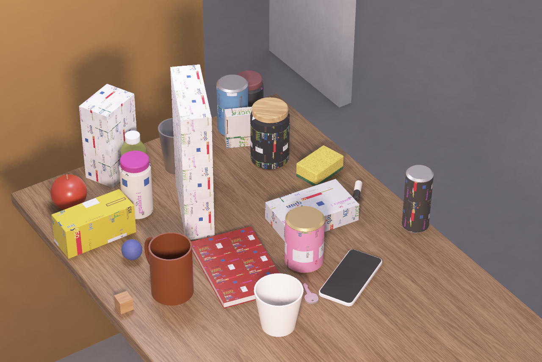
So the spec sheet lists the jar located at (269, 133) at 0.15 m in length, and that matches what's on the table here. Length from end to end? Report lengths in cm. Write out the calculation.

Physical size = 15.0 cm (your figure)
Answer: 15.0 cm
